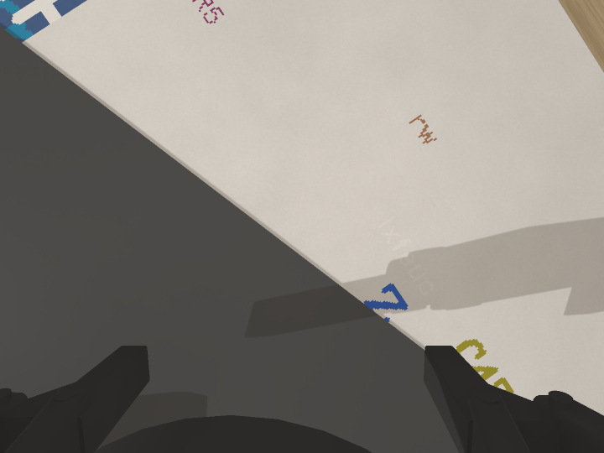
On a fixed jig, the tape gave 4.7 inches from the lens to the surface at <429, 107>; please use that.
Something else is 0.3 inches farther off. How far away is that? 5 inches
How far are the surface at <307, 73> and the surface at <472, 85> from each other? 1.9 inches
